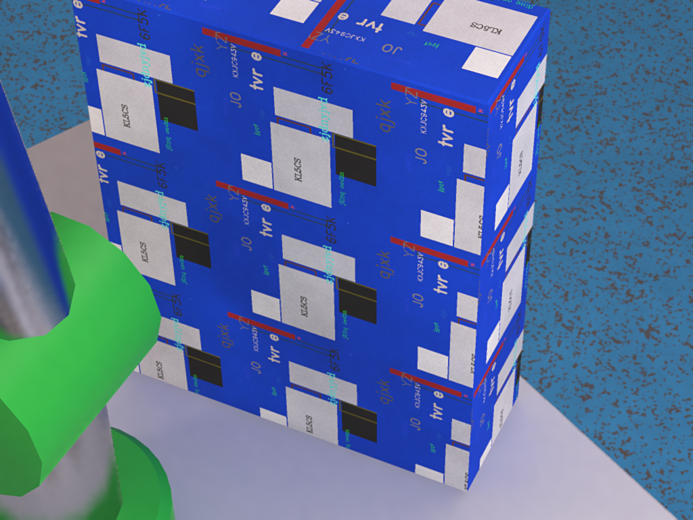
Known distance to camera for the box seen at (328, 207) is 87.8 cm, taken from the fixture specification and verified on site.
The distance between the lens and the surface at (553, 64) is 265.1 cm.
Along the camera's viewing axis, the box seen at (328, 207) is 87.8 cm out.
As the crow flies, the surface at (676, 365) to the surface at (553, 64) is 60.9 cm.
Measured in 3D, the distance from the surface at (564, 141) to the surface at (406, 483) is 158.9 cm.
